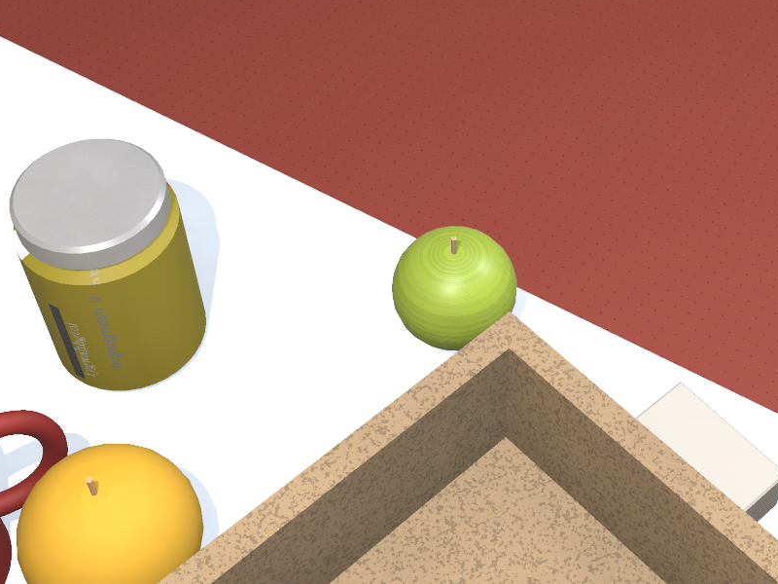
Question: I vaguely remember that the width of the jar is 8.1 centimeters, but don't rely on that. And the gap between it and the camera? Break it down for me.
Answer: Real size: about 6.8 cm
Endpoints: (34, 294), (185, 233)
Apparent size = sqrt((185 - 34)^2 + (294 - 233)^2) = 163 px
Focal length: about 1380 px
Distance from the camera = focal length * real size / apparent size = 1380 * 6.8 / 163 = 57.6 cm
